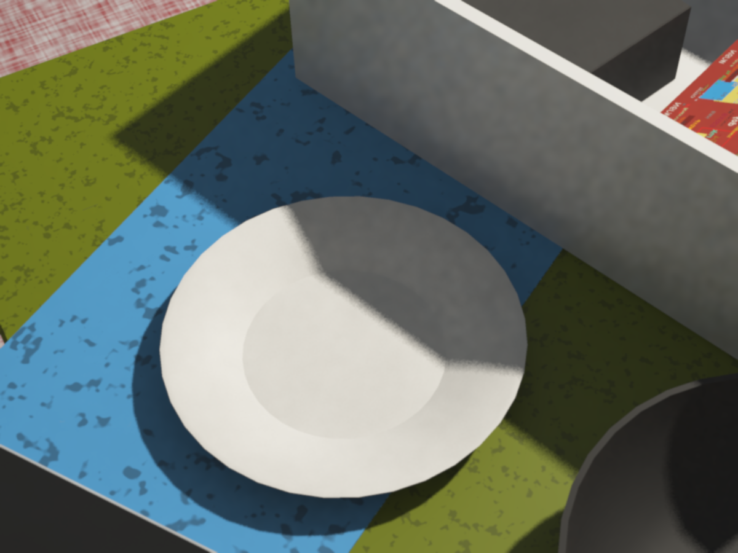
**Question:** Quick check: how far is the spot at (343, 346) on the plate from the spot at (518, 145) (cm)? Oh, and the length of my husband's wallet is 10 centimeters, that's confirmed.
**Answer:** Estimated: 14 centimeters.

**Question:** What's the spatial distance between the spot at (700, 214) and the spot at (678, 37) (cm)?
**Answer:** Somewhere around 17 centimeters.

